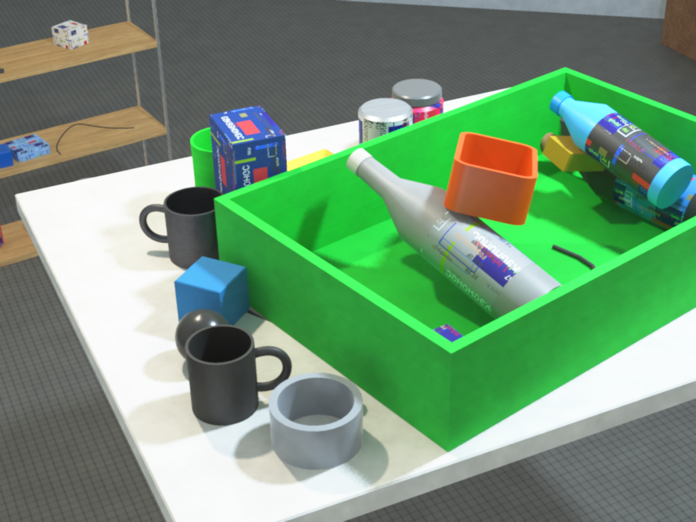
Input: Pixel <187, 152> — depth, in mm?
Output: 3428 millimetres
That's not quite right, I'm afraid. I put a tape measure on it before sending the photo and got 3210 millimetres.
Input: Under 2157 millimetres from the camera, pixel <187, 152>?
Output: No
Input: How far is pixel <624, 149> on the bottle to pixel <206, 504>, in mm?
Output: 637 millimetres
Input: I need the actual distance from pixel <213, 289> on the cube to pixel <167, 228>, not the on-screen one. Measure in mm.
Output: 164 millimetres
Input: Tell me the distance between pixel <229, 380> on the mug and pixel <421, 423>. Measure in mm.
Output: 184 millimetres
